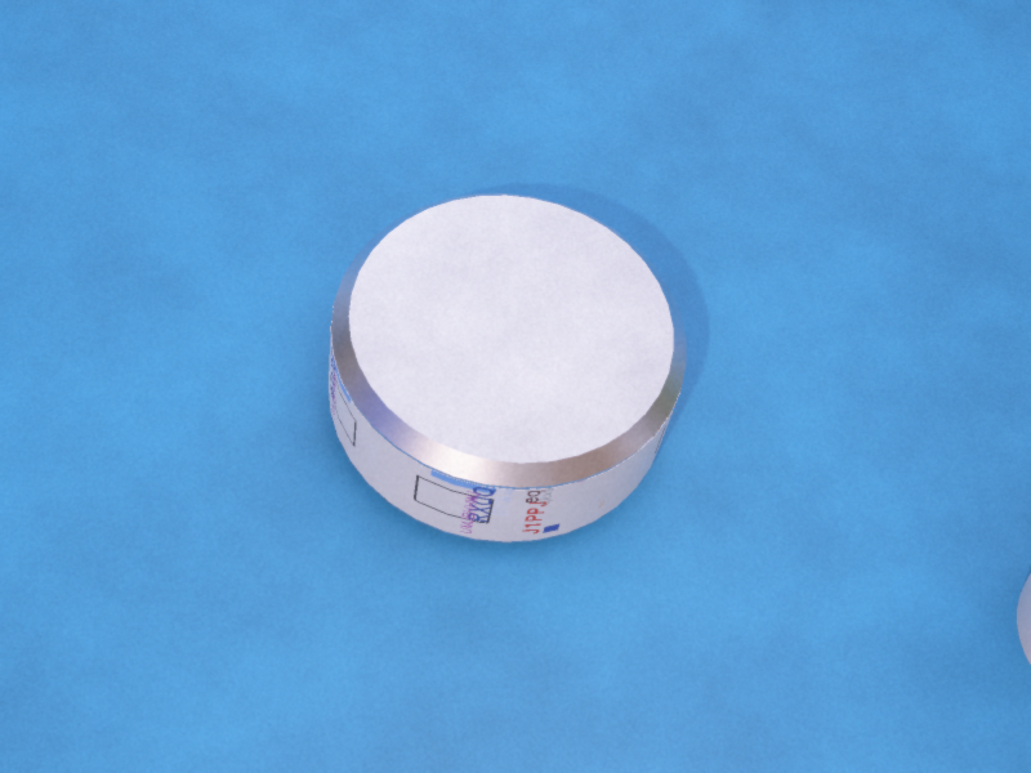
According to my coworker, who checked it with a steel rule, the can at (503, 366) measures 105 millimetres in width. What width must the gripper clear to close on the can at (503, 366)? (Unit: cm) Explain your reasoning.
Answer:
Real span ≈ 10.5 cm, as given
Answer: 10.5 cm
